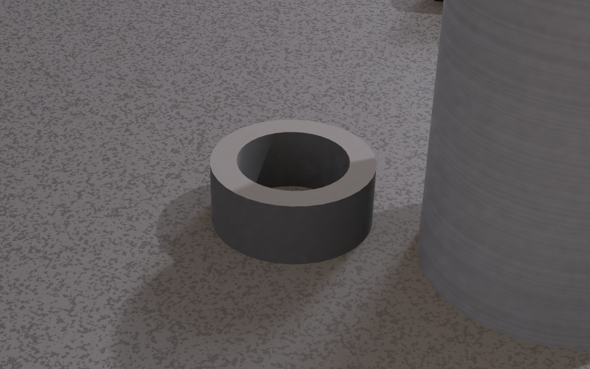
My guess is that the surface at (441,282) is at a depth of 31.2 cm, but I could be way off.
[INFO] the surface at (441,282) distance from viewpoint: 27.3 cm.
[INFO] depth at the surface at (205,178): 32.1 cm.
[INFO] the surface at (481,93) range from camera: 23.8 cm.
